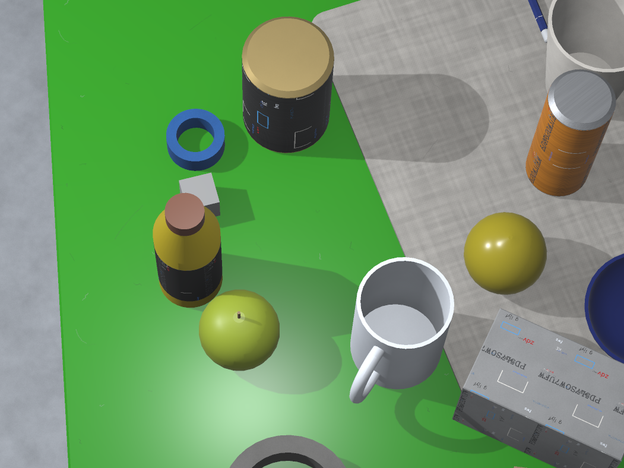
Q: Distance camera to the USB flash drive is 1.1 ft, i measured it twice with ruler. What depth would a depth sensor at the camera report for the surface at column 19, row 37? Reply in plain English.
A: The distance between the lens and the surface at column 19, row 37 is 8 ft.
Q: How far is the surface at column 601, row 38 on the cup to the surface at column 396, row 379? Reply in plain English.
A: Straight-line distance, the surface at column 601, row 38 on the cup to the surface at column 396, row 379: 1.2 ft.
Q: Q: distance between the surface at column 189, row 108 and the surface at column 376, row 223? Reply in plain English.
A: A straight line from the surface at column 189, row 108 to the surface at column 376, row 223 would be 0.6 ft long.
